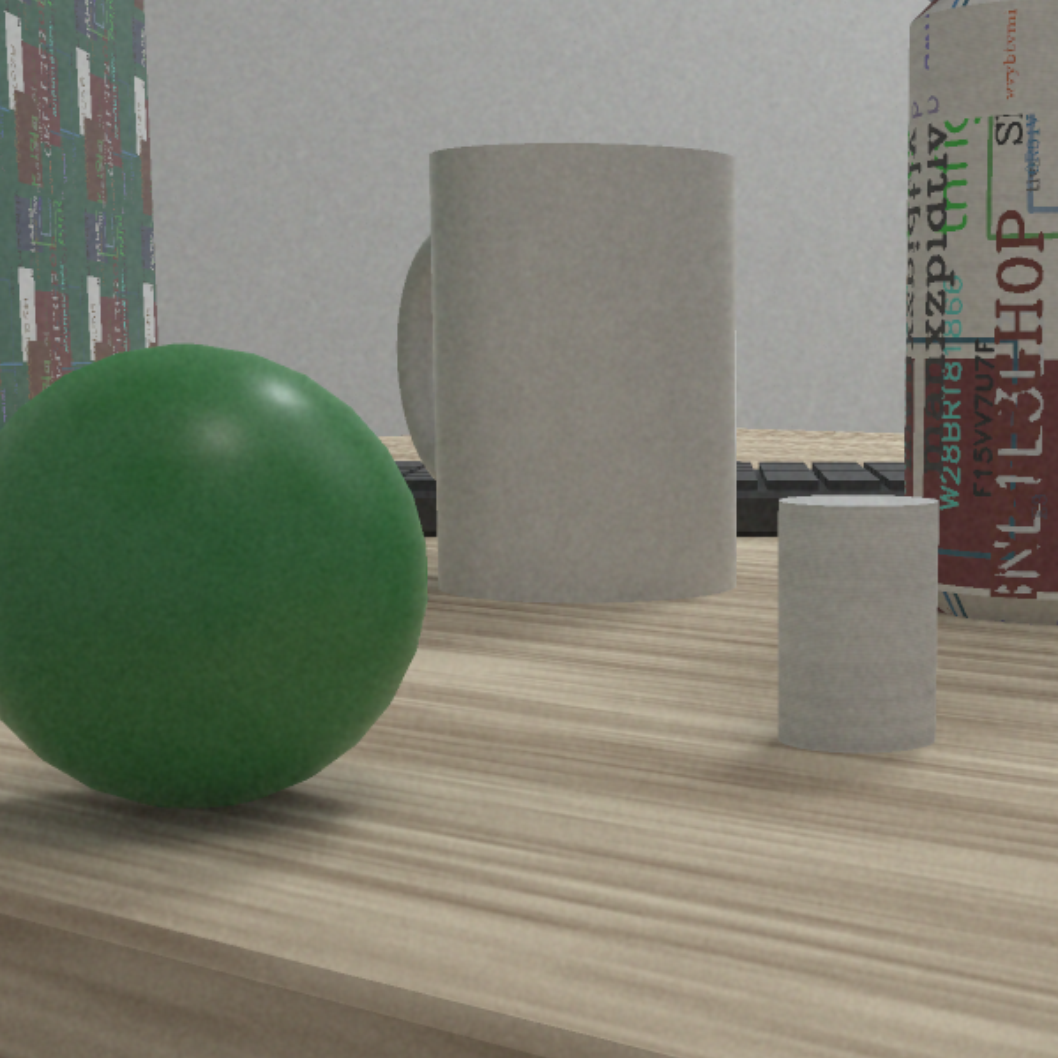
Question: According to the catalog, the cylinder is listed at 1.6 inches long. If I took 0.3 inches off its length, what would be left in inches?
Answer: 1.3 inches

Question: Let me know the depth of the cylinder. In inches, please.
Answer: roughly 13 inches

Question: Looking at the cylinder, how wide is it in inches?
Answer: roughly 1 inch

